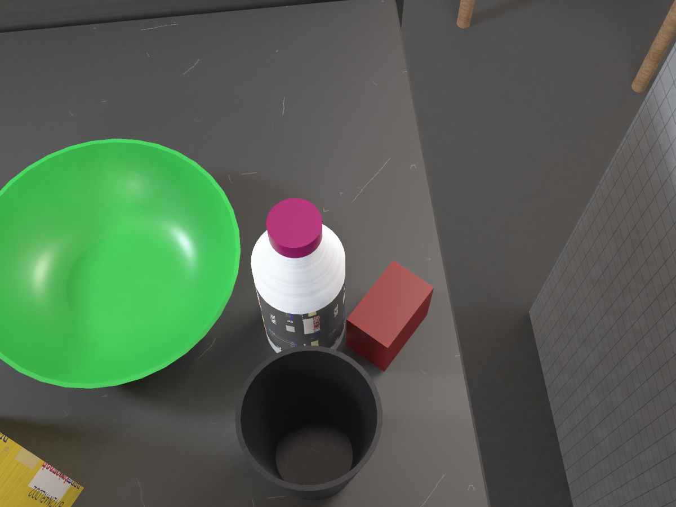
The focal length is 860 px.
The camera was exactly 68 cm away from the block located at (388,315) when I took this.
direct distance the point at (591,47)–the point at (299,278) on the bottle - 181 cm
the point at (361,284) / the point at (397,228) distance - 6 cm
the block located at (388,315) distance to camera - 68 cm
